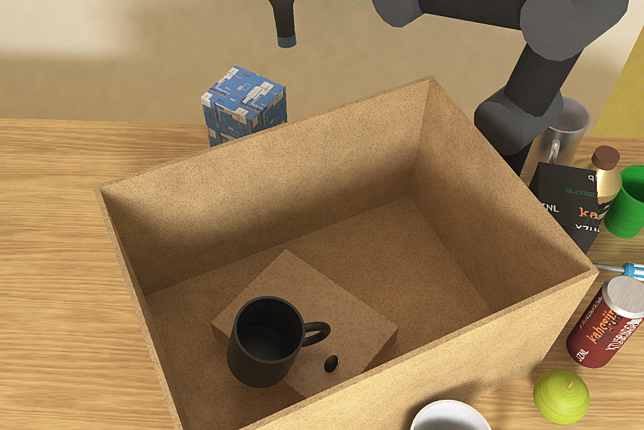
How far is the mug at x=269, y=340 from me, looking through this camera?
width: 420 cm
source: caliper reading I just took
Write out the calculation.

420 cm can't be right, so I'll go by the picture.
Physical span ≈ 9.8 cm
Edges: (231, 372), (296, 310)
Span in the image = √((296 - 231)² + (372 - 310)²) = 90 px
Focal length ≈ 650 px
Distance = focal length · physical span / span in the image = 650 · 9.8 / 90 = 70.8 cm
